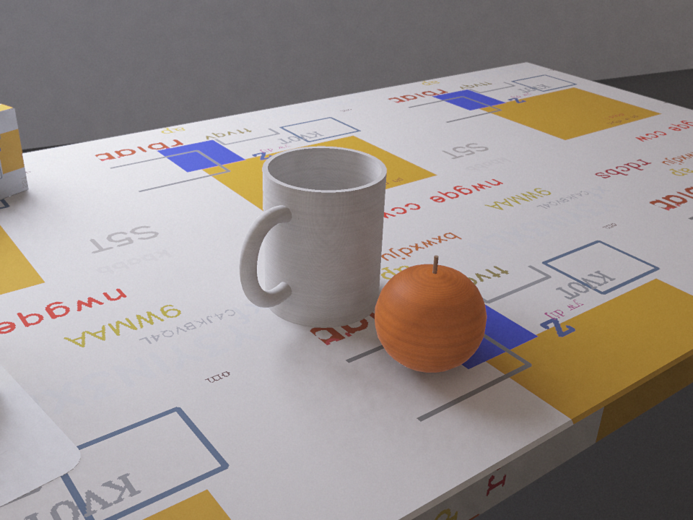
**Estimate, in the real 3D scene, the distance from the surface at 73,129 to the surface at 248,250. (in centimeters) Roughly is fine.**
Roughly 277 centimeters.

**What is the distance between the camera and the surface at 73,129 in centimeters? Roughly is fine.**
Somewhere near 296 centimeters.

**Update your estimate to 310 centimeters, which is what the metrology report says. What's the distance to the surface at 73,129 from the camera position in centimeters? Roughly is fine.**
310 centimeters from the camera.

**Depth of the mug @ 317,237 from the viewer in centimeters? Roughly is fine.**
Depth: 46 centimeters.

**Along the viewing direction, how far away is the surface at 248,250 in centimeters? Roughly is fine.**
It's 44 centimeters away.

